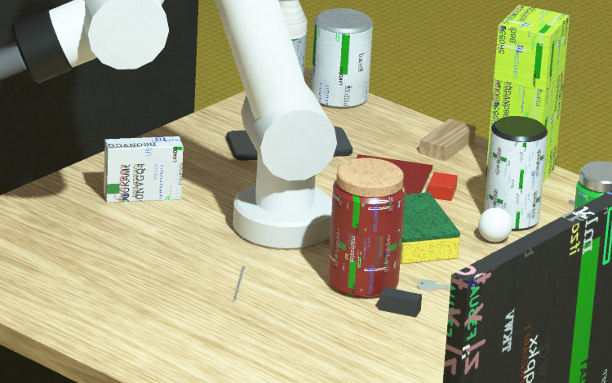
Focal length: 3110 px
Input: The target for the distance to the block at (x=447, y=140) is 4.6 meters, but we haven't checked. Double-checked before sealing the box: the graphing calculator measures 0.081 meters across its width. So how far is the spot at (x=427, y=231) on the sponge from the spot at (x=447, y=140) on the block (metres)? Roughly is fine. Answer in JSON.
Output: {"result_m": 0.3}
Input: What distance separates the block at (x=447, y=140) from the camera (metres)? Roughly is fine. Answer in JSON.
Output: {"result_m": 3.8}
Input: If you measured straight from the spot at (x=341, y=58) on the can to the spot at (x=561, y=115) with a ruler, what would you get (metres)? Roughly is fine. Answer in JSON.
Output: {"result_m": 2.3}
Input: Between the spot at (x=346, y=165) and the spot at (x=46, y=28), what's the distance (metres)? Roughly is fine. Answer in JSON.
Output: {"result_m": 0.4}
